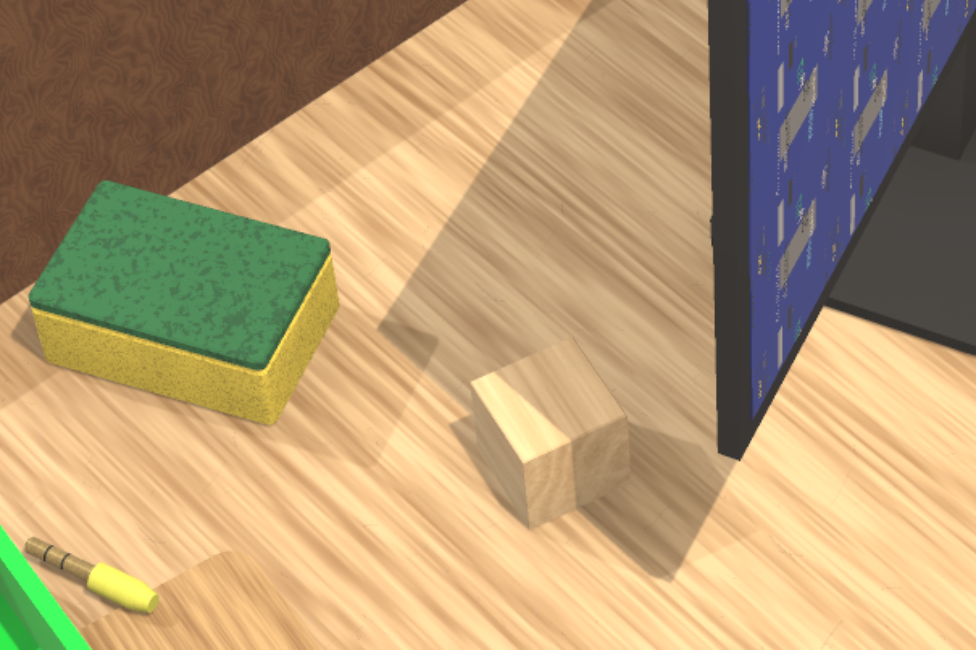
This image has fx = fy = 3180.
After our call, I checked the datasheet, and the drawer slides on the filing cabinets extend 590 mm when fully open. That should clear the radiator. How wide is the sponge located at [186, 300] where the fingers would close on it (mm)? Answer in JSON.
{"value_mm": 72}
